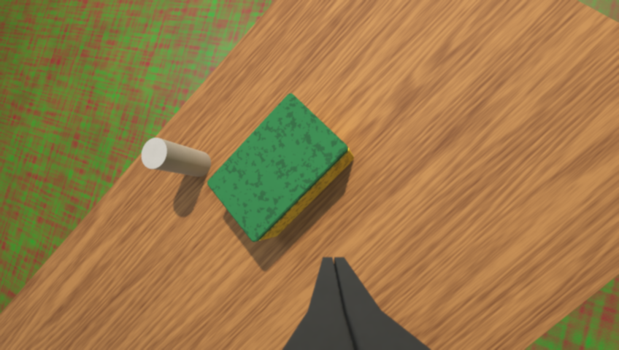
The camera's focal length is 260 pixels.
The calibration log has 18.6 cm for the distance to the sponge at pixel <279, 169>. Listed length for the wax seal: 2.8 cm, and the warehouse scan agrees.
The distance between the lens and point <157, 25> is 29.1 cm.
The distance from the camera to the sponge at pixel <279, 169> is 18.6 cm.
